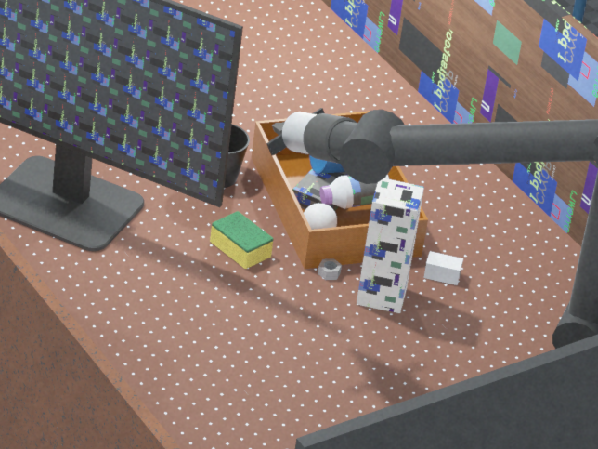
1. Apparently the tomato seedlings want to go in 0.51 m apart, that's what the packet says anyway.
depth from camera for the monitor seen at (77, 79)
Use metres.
roughly 4.3 m
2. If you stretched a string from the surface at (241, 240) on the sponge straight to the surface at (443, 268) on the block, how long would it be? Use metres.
roughly 0.3 m
